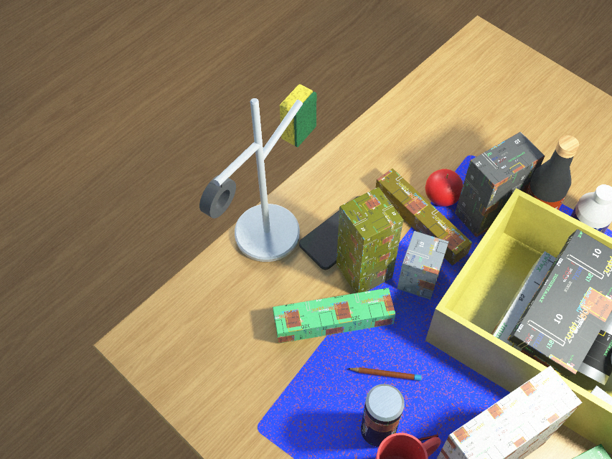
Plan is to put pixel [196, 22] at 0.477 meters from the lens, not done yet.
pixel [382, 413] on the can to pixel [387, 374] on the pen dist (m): 0.164
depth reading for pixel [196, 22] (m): 2.521
